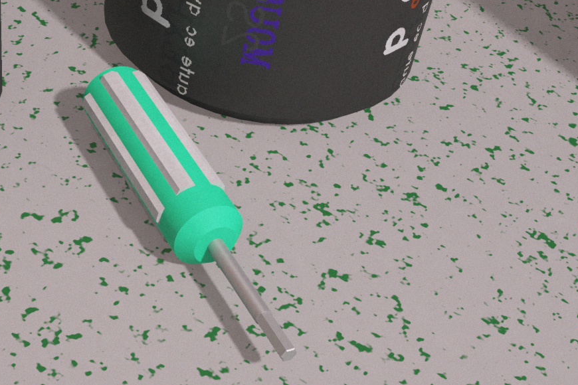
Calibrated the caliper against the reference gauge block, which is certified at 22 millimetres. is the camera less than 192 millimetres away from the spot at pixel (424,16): no
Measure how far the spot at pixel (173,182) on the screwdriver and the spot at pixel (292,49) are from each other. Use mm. 48 millimetres
